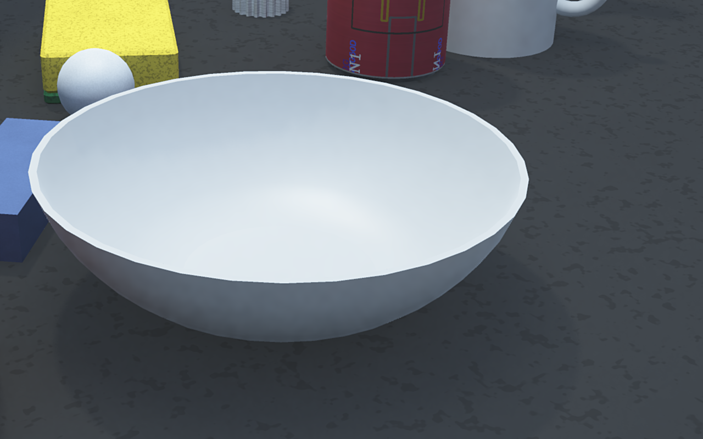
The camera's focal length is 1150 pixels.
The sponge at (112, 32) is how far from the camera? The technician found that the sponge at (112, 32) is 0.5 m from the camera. It's 0.5 m, as stated.
